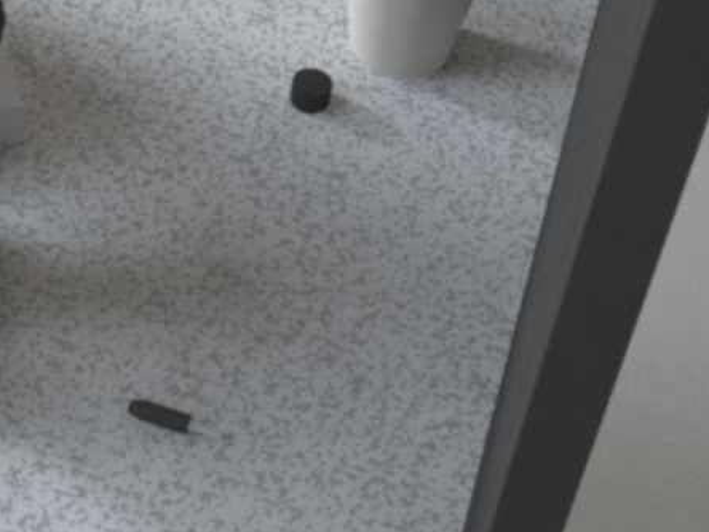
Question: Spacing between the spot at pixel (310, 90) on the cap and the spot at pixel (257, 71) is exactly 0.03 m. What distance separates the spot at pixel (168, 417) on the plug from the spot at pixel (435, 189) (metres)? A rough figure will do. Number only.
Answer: 0.17

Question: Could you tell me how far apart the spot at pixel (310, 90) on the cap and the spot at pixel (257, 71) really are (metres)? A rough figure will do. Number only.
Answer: 0.03

